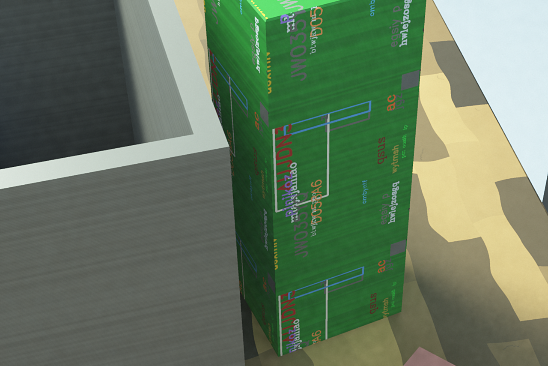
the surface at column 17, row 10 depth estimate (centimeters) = 58
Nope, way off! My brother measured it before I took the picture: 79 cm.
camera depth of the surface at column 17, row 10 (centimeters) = 79
